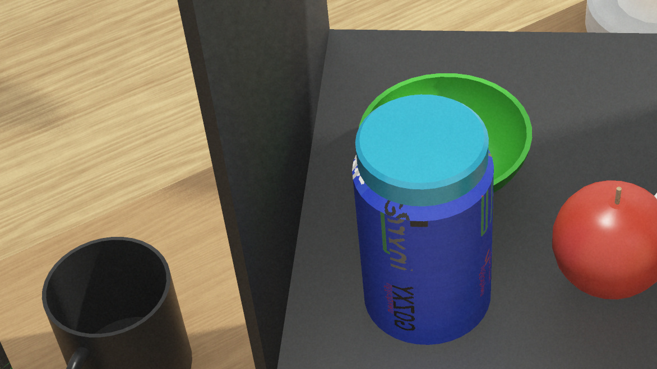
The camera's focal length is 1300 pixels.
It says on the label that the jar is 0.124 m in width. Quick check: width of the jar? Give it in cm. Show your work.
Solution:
True size = 12.4 cm (given)
Answer: 12.4 cm
